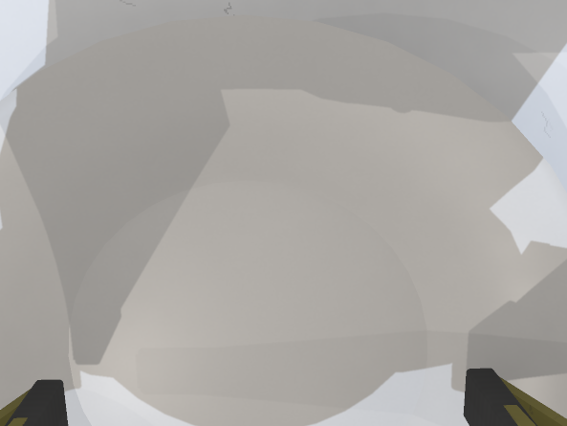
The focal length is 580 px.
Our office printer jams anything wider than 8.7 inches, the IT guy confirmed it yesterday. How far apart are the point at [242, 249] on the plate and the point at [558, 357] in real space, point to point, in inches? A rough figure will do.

approx 3 inches

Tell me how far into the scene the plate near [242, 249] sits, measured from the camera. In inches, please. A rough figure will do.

Roughly 5 inches.

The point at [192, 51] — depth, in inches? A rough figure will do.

I'd say 4 inches.

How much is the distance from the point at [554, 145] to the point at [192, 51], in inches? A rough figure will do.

I get 3 inches.

